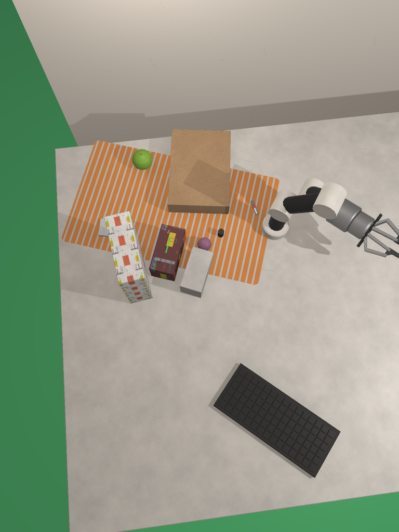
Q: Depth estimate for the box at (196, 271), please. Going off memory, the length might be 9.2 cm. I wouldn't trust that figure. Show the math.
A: Actual span ≈ 12.7 cm
Endpoints: (189, 294), (203, 249)
Span in pixels = sqrt((203 - 189)^2 + (294 - 249)^2) = 47 px
Focal length ≈ 460 px
Distance = focal length * actual span / span in pixels = 460 * 12.7 / 47 = 124.3 cm
